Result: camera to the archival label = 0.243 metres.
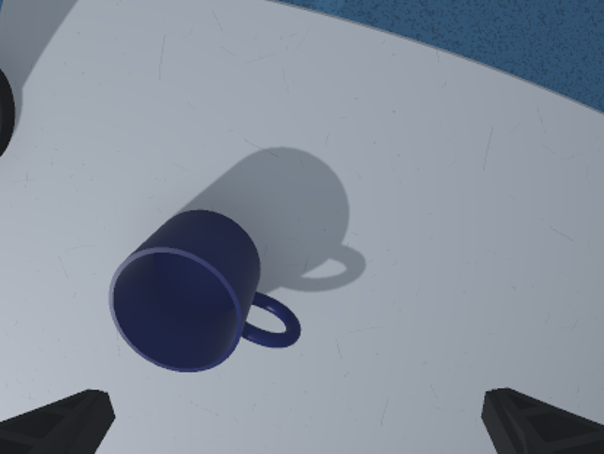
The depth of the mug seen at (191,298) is 0.339 metres.
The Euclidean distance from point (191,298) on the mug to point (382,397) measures 0.176 metres.
